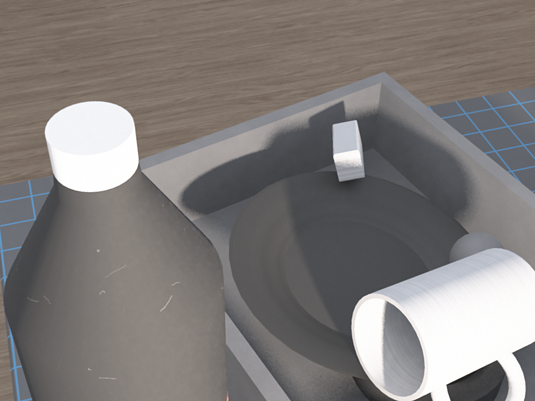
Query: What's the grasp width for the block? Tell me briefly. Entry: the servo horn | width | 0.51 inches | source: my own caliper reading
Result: Approximately 0.9 inches.
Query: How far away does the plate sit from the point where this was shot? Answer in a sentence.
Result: It's 24.1 inches away.
